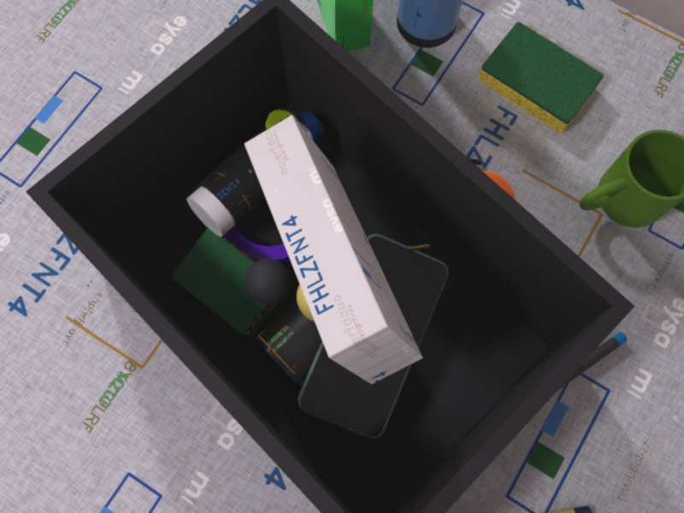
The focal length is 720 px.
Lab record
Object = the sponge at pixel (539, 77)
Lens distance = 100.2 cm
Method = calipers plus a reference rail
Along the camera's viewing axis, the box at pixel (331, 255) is 64.1 cm out.
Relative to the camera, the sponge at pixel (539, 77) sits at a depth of 100.2 cm.
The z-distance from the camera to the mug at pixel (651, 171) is 99.4 cm.
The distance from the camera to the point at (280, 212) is 67.7 cm.
